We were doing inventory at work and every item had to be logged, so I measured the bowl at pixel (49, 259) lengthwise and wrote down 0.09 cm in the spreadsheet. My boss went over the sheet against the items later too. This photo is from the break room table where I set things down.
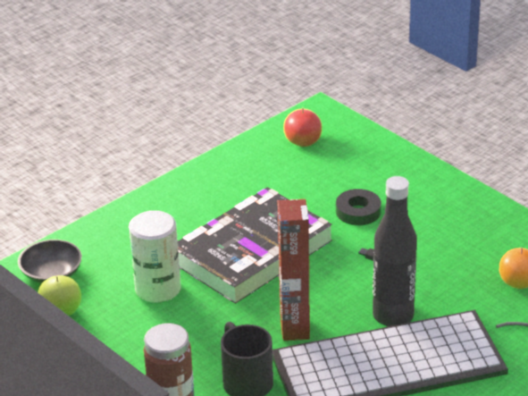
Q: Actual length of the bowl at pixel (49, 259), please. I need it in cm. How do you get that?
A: 0.09 cm can't be right, so I'll go by the picture.
Distance from the camera ≈ 234.3 cm
Edge pixels: (19, 266), (81, 253)
Size in the image = √((81 − 19)² + (266 − 253)²) = 63 px
Focal length ≈ 1600 px
Physical size = distance from the camera × size in the image / focal length = 234.3 × 63 / 1600 = 9.2 cm
